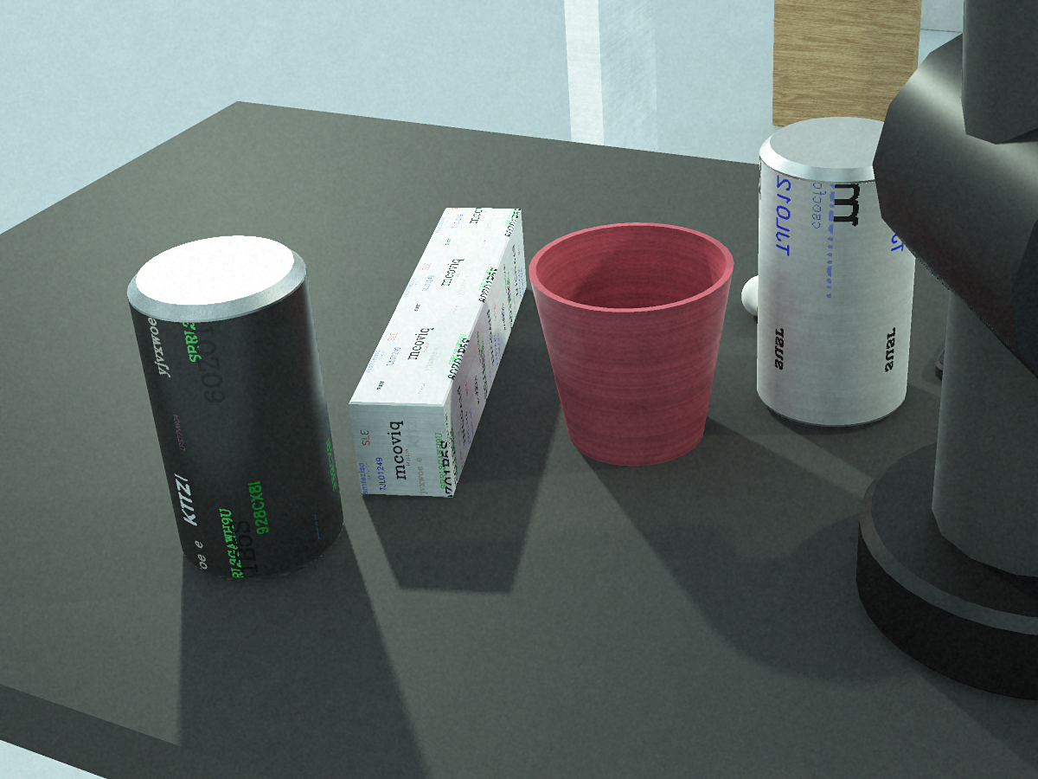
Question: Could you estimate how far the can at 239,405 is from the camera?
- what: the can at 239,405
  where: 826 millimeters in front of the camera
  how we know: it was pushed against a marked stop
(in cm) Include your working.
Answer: Depth ~ 82.6 cm (given)
There's nothing to calculate: the depth is 82.6 cm.
